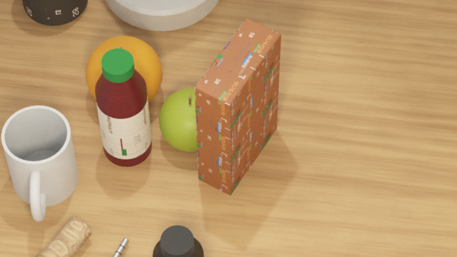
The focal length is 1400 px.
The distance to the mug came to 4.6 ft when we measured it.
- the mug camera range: 4.6 ft
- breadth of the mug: 0.2 ft
